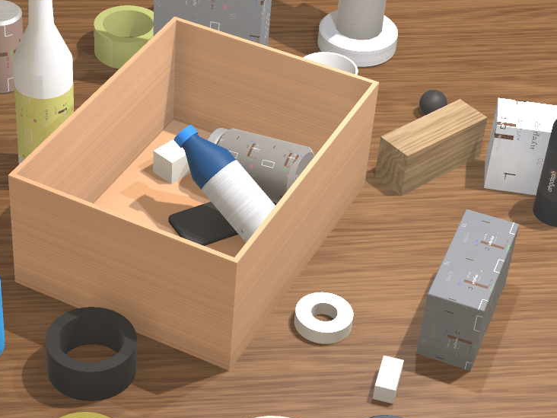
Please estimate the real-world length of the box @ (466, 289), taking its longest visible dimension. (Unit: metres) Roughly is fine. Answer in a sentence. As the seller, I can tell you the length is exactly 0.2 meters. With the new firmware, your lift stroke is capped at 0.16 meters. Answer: It's 0.2 meters long.
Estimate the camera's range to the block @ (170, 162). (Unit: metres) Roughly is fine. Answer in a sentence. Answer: The camera is 2 meters from the block @ (170, 162).
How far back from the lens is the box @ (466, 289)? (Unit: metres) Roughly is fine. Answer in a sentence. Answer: The camera is 1.7 meters from the box @ (466, 289).
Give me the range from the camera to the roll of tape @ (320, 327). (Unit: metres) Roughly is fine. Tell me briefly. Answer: 1.8 meters from the camera.
